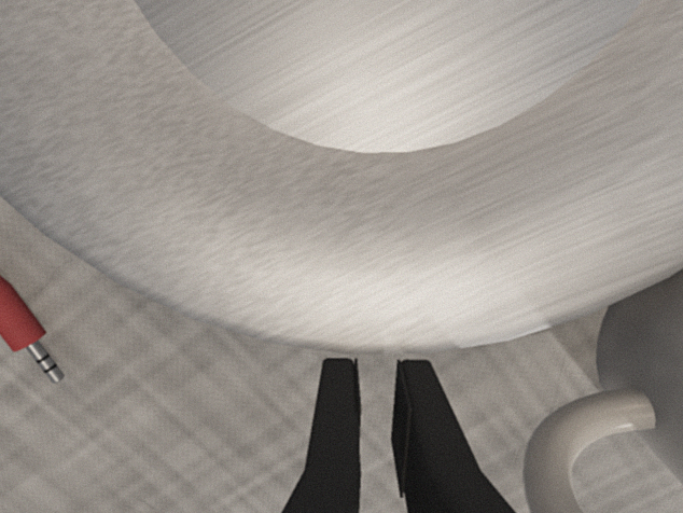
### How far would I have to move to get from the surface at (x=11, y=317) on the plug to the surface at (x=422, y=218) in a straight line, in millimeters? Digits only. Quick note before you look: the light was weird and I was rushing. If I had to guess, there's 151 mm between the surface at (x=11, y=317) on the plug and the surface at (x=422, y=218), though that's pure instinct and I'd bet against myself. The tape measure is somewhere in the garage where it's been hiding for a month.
111

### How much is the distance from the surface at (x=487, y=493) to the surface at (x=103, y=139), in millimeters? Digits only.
99

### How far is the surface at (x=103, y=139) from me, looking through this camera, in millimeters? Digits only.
91

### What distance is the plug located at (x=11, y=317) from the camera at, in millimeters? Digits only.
110

